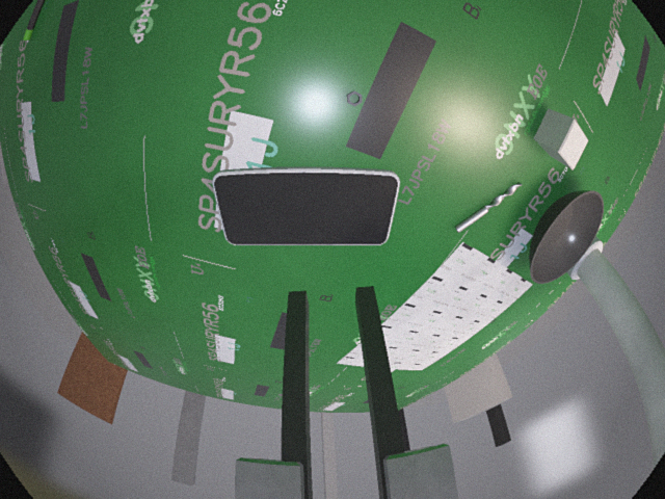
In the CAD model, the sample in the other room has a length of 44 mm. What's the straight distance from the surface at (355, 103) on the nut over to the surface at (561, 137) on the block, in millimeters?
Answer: 178
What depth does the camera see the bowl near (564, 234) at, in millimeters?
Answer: 225
